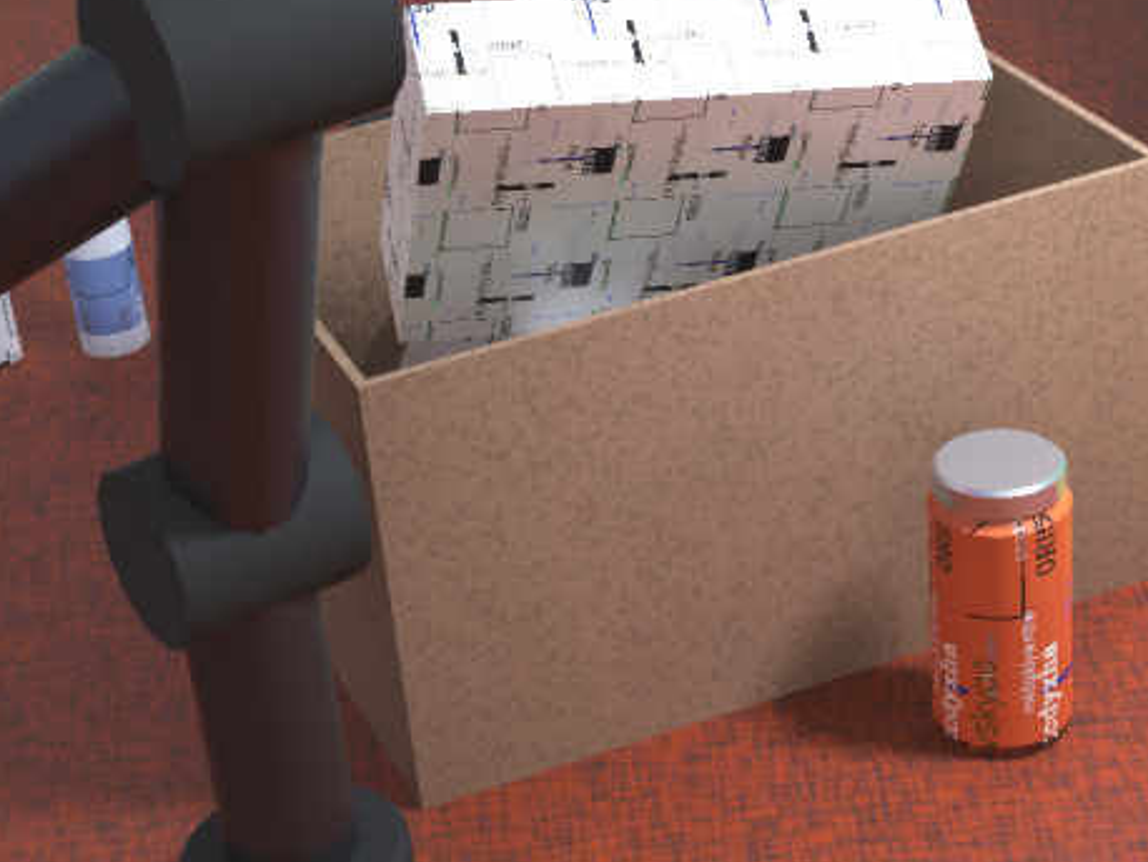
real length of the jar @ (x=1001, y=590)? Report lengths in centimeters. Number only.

14.5

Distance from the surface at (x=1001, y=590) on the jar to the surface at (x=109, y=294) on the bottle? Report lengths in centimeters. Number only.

66.5

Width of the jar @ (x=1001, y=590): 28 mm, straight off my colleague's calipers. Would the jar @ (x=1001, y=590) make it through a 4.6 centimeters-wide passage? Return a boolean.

True

